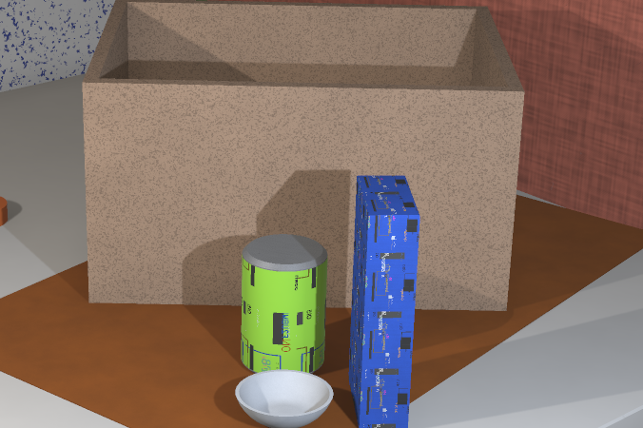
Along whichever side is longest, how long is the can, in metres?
0.12
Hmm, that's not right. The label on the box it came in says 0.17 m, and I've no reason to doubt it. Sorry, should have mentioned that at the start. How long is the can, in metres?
0.17
